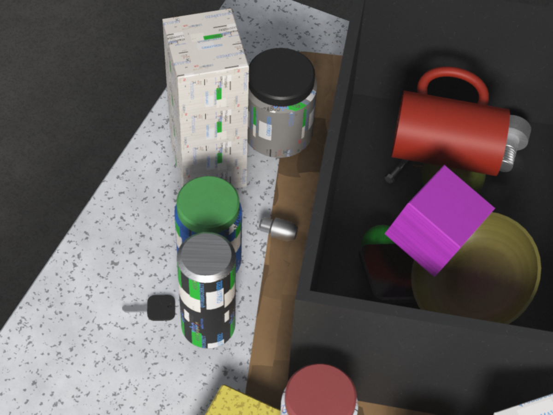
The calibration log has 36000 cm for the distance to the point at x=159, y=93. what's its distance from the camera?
36000 cm can't be right. It looks like about 224.3 cm.
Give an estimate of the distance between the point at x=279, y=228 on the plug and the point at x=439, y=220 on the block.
approx. 21.2 cm
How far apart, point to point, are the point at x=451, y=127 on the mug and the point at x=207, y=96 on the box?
approx. 23.6 cm
